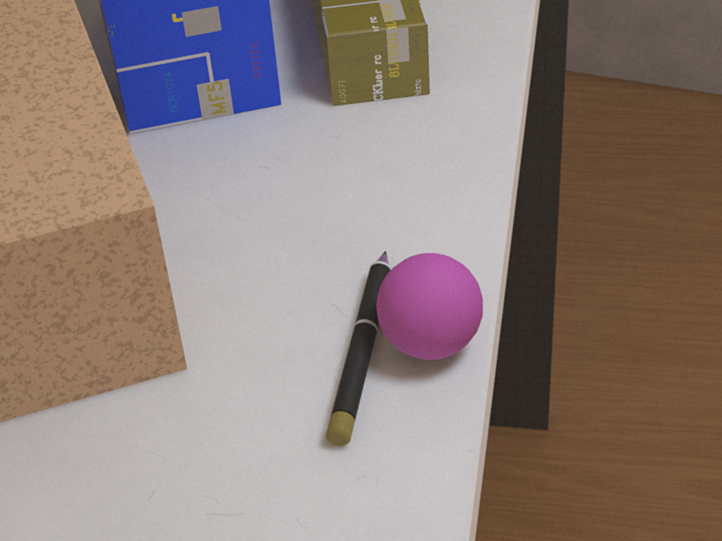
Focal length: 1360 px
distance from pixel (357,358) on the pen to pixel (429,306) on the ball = 0.037 m.
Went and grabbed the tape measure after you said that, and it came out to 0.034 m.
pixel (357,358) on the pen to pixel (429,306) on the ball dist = 0.034 m.
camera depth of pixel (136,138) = 0.586 m.
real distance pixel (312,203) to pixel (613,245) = 0.996 m.
